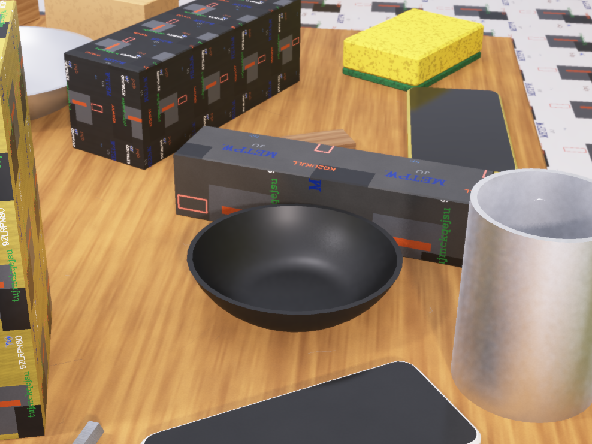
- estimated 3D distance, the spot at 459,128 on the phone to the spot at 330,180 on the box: 19.1 cm
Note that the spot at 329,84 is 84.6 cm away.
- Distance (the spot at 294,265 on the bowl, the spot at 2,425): 19.7 cm
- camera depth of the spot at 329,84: 84.6 cm
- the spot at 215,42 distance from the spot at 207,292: 27.1 cm
